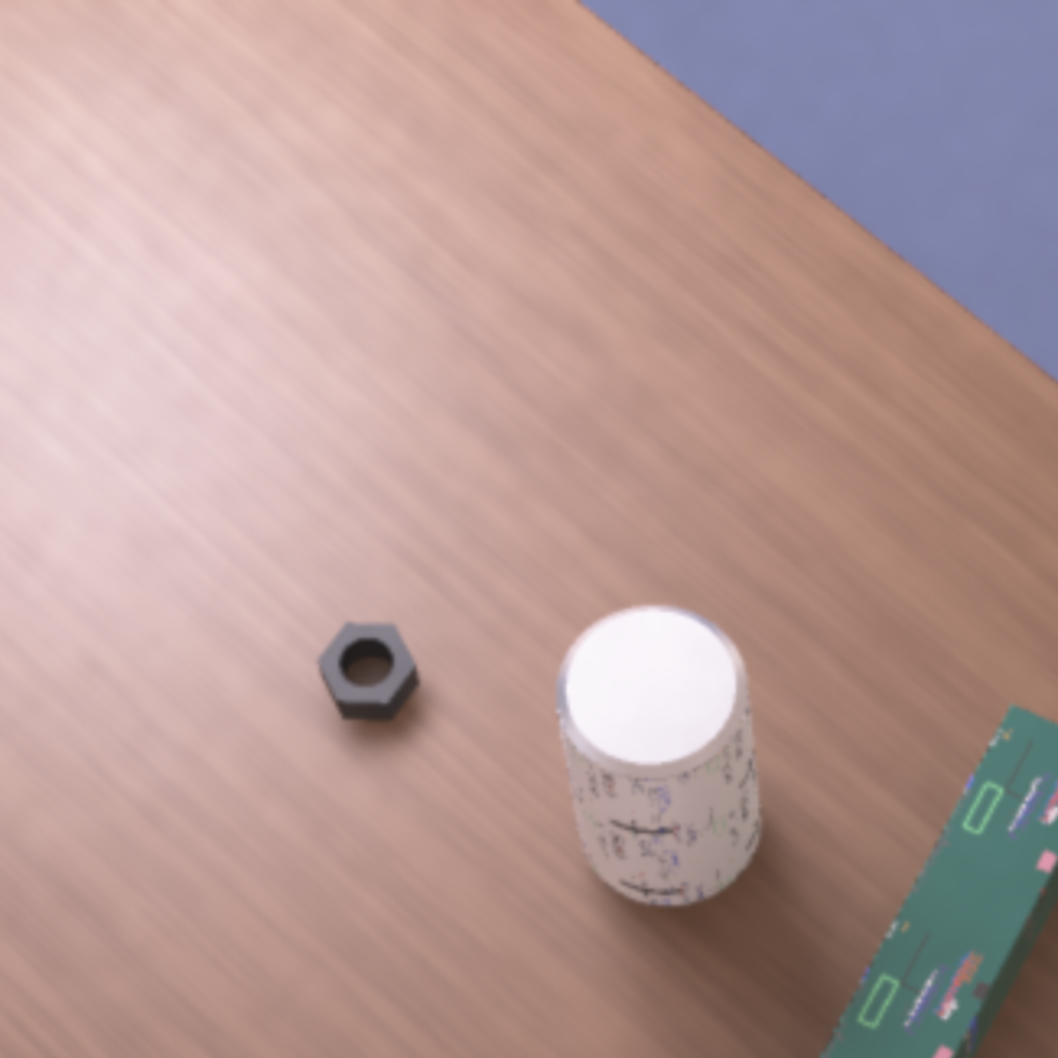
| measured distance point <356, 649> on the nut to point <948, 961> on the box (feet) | 0.8 |
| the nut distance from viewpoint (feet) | 6.3 |
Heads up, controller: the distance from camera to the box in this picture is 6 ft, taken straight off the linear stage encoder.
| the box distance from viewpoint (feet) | 6 |
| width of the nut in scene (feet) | 0.1 |
